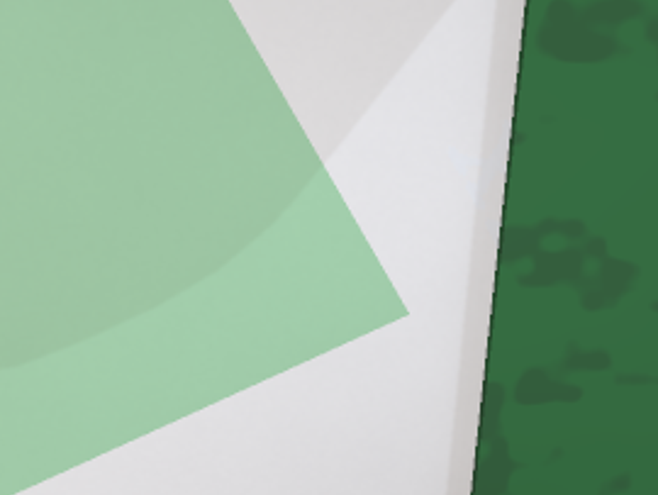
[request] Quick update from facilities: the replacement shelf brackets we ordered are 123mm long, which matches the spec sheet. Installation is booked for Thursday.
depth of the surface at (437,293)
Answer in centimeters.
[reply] Close to 13.6 centimeters.
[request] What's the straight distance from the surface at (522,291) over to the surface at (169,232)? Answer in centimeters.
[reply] approx 3.6 centimeters
